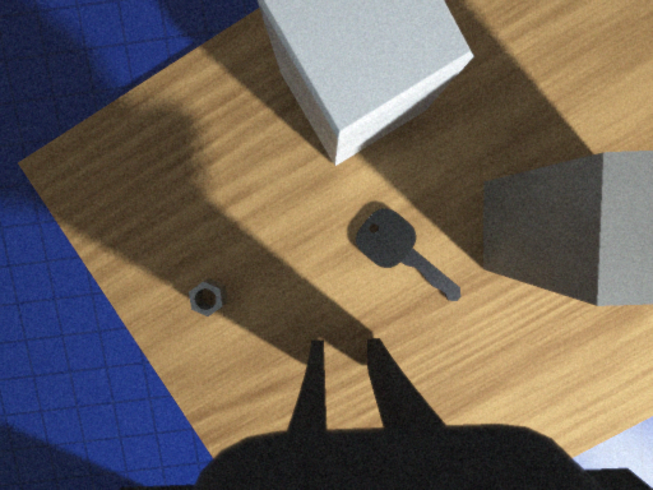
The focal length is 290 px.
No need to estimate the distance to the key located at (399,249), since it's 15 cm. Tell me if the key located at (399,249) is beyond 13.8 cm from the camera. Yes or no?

yes

